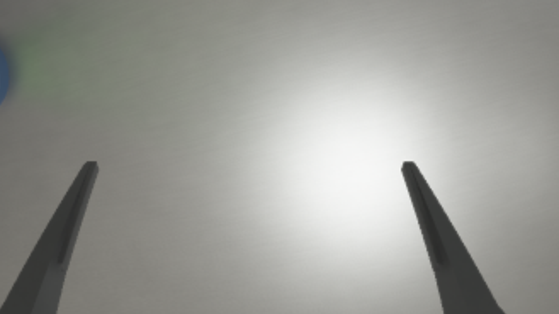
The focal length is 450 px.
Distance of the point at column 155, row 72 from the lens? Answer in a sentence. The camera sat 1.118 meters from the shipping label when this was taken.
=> It's about 0.397 meters away.
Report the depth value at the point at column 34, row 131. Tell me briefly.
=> Roughly 0.429 meters from the viewpoint.
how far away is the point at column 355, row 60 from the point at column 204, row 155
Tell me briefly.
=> Around 0.164 meters, point to point.
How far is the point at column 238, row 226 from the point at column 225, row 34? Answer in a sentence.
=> They're about 0.185 meters apart.
